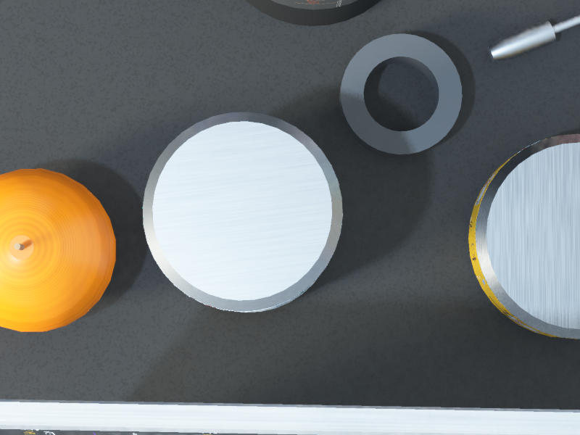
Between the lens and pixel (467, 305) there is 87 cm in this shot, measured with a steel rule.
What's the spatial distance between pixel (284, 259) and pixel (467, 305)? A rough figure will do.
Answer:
approx. 16 cm
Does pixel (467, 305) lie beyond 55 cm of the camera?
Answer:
yes
